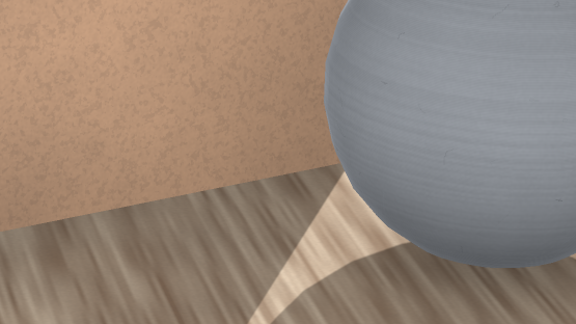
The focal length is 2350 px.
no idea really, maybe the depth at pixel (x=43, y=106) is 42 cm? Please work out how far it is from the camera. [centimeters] 44.7 cm
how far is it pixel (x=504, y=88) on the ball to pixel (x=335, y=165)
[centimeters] 9.3 cm
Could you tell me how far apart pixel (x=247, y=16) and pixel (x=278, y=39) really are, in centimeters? 1 cm
